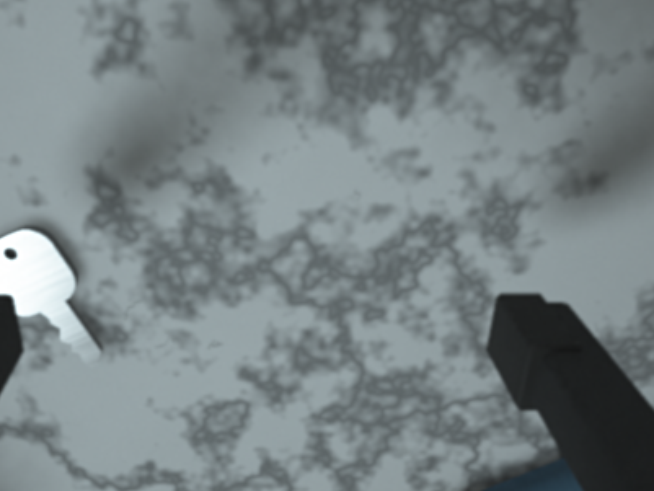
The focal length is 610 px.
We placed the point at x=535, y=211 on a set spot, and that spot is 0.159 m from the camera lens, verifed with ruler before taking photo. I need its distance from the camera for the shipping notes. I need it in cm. 15.9 cm
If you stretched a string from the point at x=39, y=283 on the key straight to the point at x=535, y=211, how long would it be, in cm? About 12.8 cm
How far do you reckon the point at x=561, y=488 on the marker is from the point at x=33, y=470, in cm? About 15.7 cm
